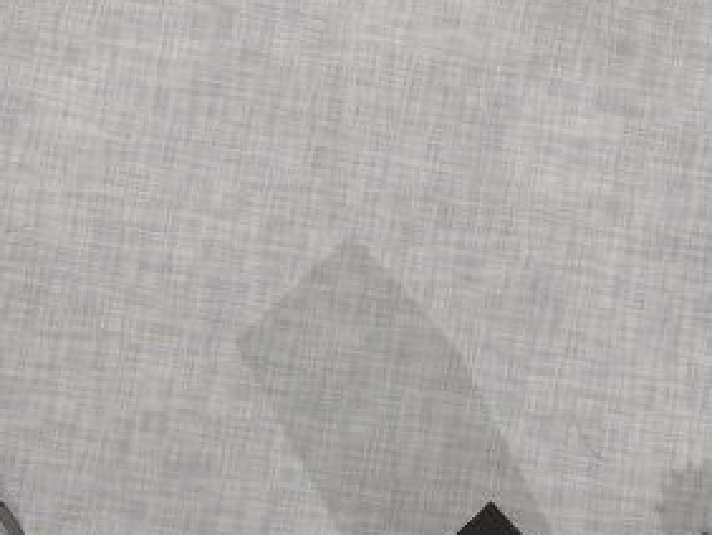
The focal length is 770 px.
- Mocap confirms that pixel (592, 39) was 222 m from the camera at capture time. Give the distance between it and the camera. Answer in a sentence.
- It looks closer to 222 millimeters, so I'd double-check that 222 m.
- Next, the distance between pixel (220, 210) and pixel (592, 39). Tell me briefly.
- Around 119 millimeters, point to point.
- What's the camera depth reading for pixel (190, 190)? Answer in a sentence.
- It's roughly 213 millimeters from the lens.
